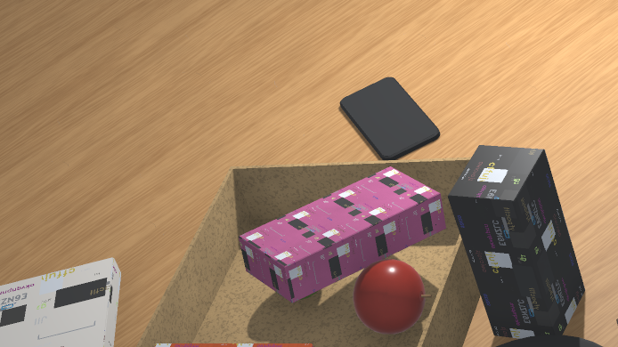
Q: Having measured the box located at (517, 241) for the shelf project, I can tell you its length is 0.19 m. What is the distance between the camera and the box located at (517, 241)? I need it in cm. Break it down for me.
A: Real span = 19.0 cm, as given
Edges: (488, 146), (542, 334)
Span in the image = √((542 - 488)² + (334 - 146)²) = 196 px
Focal length ≈ 1900 px
Distance = focal length × real span / span in the image = 1900 × 19.0 / 196 = 184.2 cm
